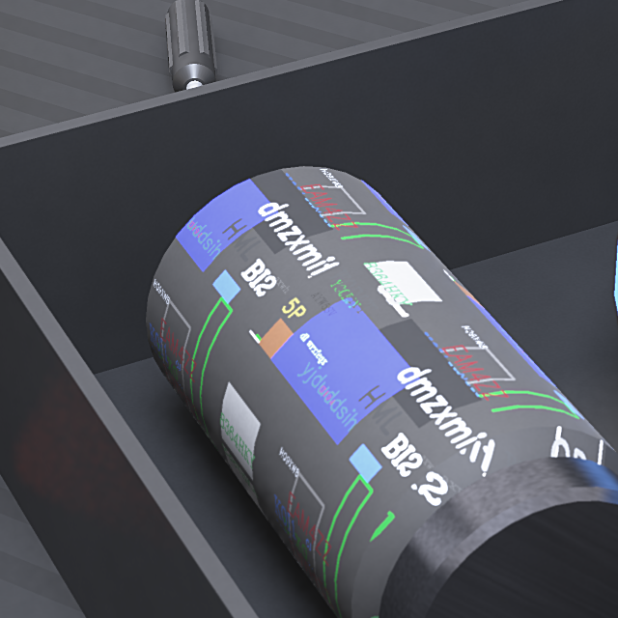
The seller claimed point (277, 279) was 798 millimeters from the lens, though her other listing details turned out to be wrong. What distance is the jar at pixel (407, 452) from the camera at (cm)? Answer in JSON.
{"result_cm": 54.3}
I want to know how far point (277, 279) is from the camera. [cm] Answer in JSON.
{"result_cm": 59.5}
